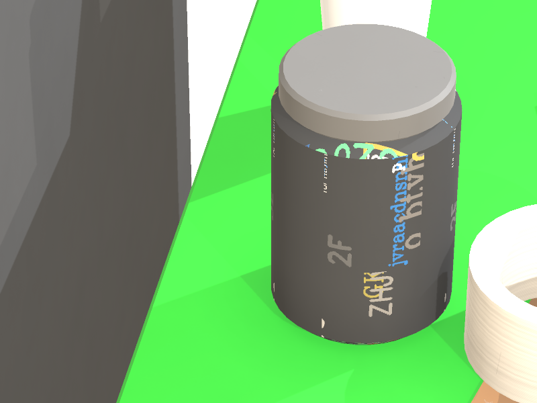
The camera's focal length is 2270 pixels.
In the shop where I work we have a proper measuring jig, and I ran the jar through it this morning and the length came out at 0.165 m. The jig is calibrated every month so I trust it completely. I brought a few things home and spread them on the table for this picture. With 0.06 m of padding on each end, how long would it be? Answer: 0.285 m
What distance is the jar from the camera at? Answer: 1.117 m
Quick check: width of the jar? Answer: 0.095 m
